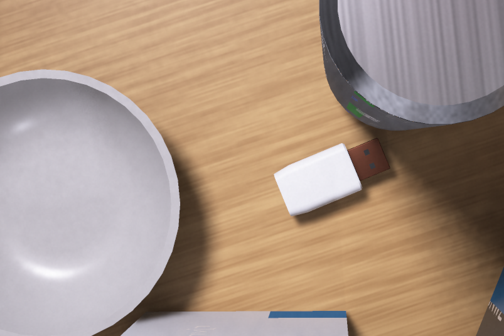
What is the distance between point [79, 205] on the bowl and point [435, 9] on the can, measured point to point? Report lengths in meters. 0.181
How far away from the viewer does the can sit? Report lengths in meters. 0.188
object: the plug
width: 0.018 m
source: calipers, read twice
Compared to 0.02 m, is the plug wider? no
